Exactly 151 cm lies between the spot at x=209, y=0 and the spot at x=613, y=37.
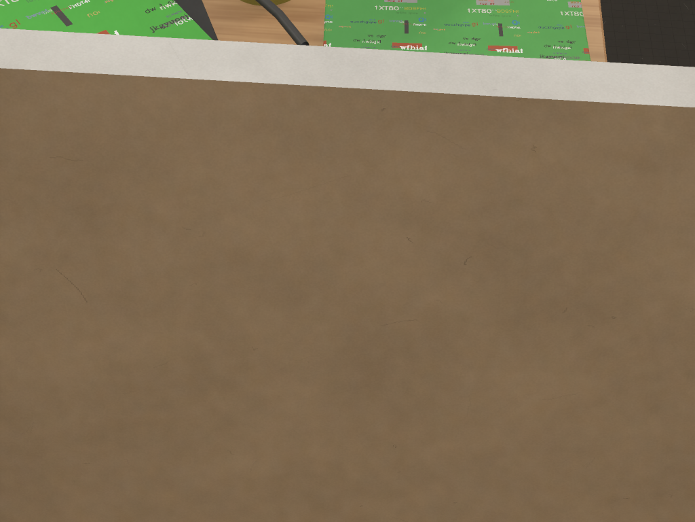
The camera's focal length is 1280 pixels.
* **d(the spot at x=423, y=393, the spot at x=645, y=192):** 13 cm
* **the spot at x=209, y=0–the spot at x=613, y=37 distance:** 151 cm
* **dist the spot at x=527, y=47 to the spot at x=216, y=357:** 41 cm
